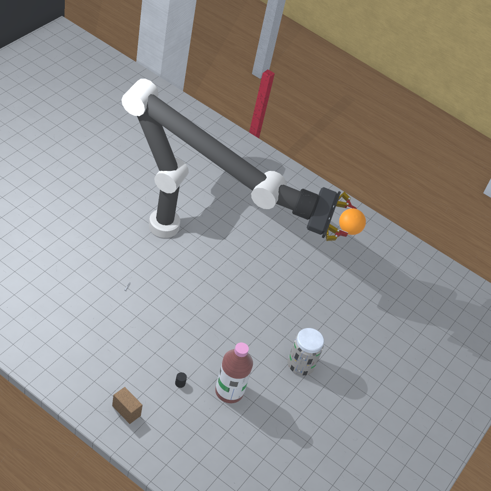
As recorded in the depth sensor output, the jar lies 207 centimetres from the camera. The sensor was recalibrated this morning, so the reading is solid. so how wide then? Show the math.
Depth ≈ 207.0 cm (your figure)
Endpoints: (292, 346), (319, 357)
Size in pixels = √((319 − 292)² + (357 − 346)²) = 29 px
Focal length ≈ 880 px
Real size = depth × size in pixels ÷ focal length = 207.0 × 29 ÷ 880 = 6.8 cm
